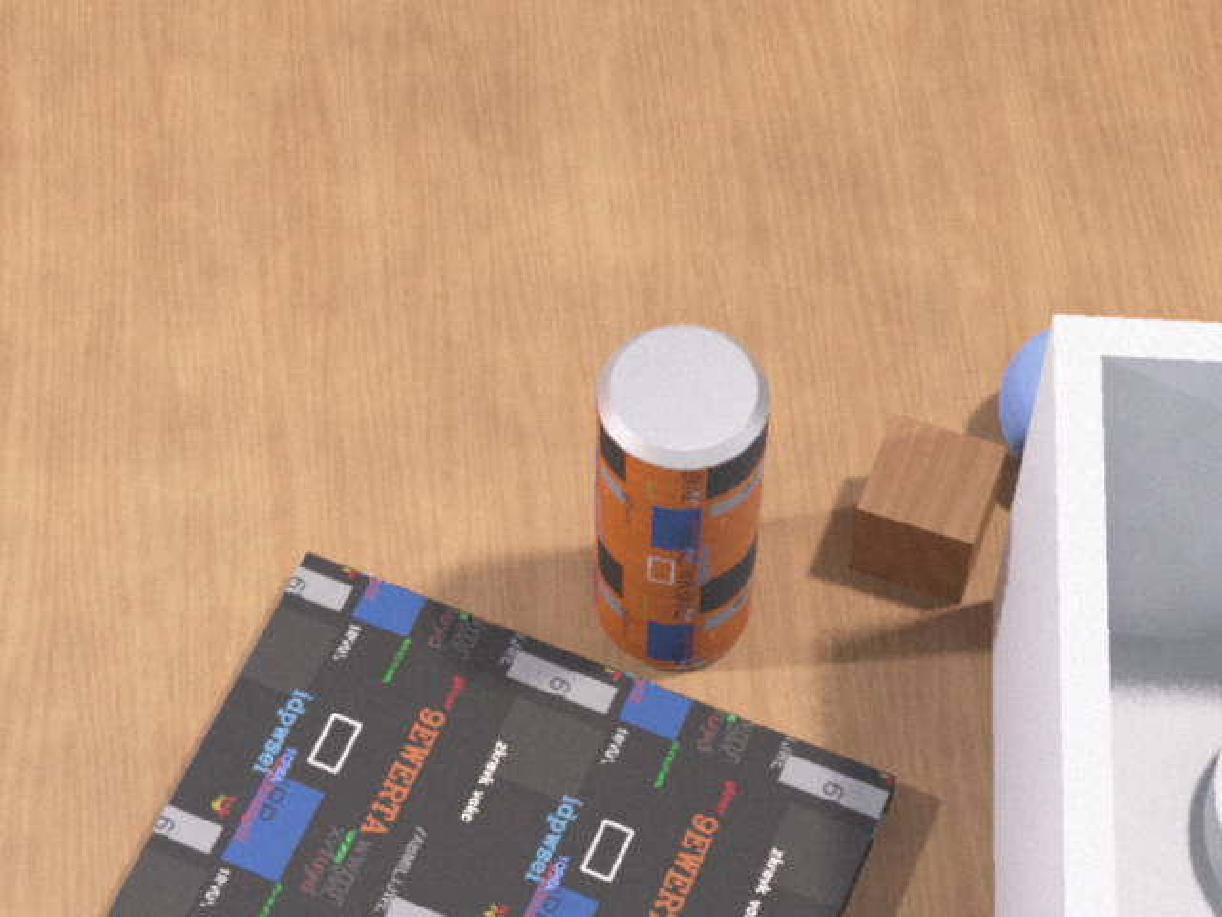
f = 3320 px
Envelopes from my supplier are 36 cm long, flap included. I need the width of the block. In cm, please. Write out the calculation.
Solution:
Depth ~ 109.8 cm
Edges: (865, 488), (987, 526)
Apparent size = sqrt((987 - 865)**2 + (526 - 488)**2) = 128 px
Actual size = depth * apparent size / focal length = 109.8 * 128 / 3320 = 4.2 cm
